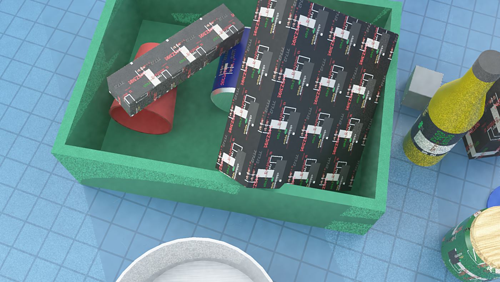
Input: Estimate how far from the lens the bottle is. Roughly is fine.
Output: I'd estimate 60 cm.
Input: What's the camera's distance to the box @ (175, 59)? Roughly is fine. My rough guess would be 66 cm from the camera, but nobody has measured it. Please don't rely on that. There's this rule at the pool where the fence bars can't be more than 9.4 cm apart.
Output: Somewhere near 65 cm.
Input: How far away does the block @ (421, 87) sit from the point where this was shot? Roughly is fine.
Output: It's roughly 73 cm from the lens.
